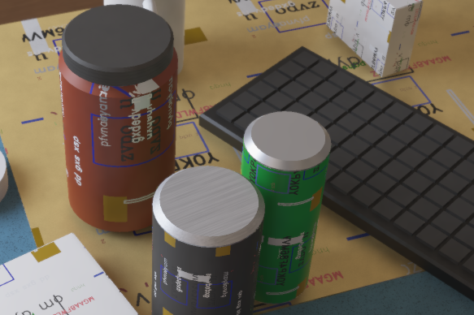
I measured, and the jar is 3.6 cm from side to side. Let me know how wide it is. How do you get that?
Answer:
Real size ≈ 3.6 cm (from the question)
No estimate is needed, so the answer is 3.6 cm.
